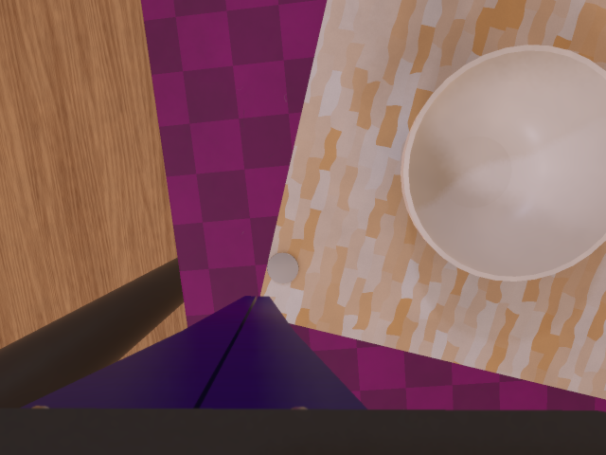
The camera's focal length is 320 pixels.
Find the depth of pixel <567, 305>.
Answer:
about 24.5 cm
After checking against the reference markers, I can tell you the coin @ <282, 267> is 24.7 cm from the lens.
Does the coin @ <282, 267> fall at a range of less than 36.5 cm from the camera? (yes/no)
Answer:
yes
